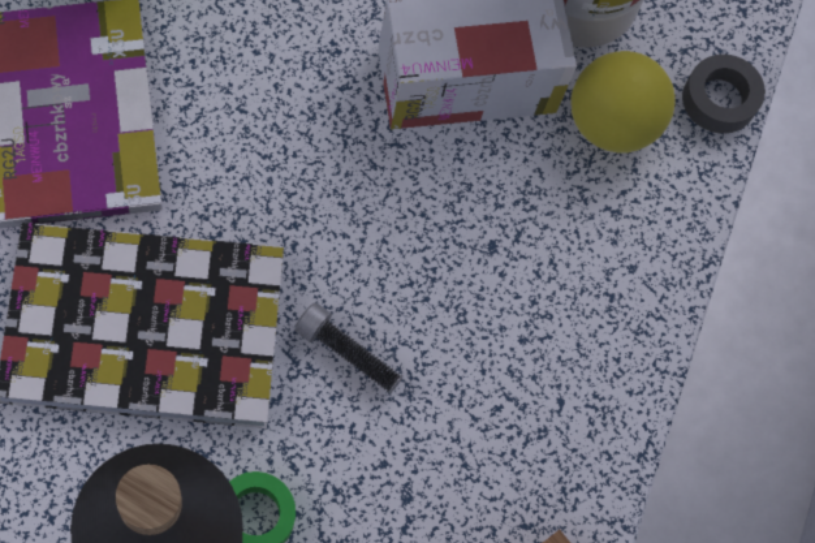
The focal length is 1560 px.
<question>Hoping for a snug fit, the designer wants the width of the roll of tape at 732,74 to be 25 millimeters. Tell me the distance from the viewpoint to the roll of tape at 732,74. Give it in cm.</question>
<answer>112.9 centimeters</answer>
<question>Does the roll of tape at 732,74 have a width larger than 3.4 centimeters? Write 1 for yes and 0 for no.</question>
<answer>1</answer>
